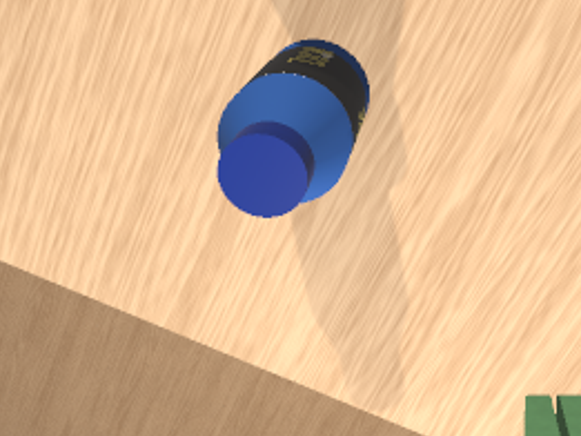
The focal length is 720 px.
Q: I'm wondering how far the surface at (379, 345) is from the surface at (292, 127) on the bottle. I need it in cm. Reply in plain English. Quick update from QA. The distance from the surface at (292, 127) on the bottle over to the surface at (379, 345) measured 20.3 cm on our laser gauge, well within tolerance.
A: Going straight from the surface at (292, 127) on the bottle to the surface at (379, 345) covers 20.3 cm.
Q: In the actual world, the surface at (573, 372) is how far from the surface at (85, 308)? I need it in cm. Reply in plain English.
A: Going straight from the surface at (573, 372) to the surface at (85, 308) covers 123.9 cm.
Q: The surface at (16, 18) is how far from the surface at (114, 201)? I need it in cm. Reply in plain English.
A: The vector from the surface at (114, 201) to the surface at (16, 18) has a length of 10.8 cm.
